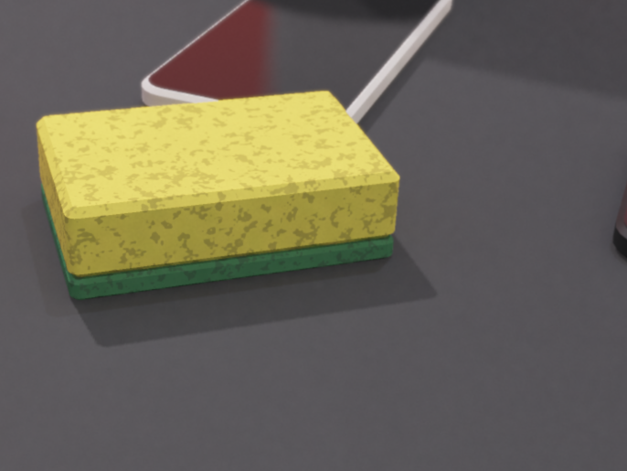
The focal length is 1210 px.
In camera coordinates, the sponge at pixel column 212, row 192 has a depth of 29.6 cm.
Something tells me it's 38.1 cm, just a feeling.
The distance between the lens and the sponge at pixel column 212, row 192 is 29.6 cm.
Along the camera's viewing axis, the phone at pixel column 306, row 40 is 43.2 cm out.
